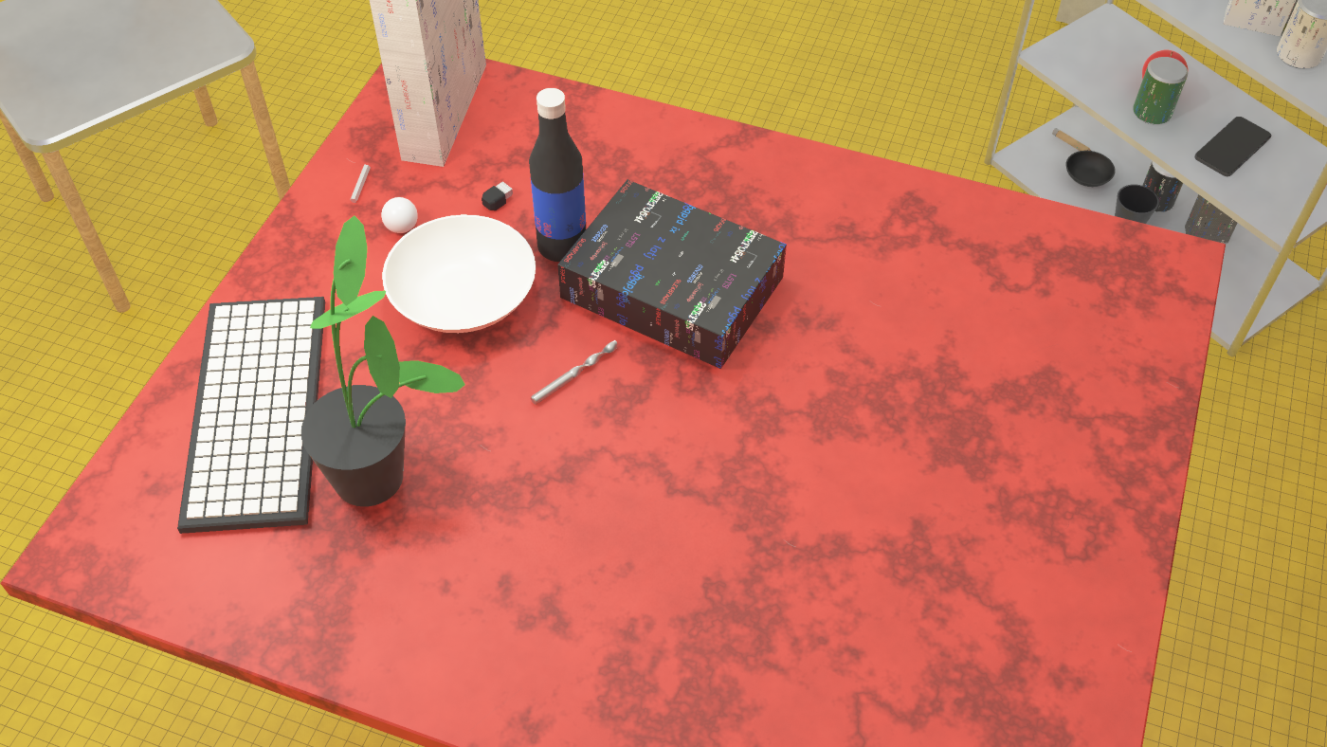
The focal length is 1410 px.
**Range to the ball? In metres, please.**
About 1.67 m.

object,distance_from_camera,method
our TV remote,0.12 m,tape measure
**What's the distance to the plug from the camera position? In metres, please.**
About 1.71 m.

